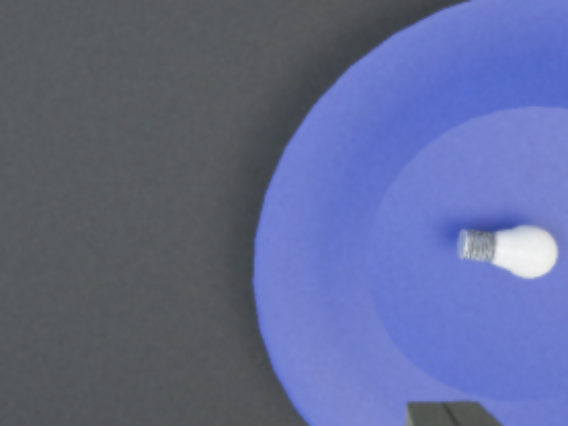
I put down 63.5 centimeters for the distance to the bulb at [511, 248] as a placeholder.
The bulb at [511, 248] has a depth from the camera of 37.4 centimeters.
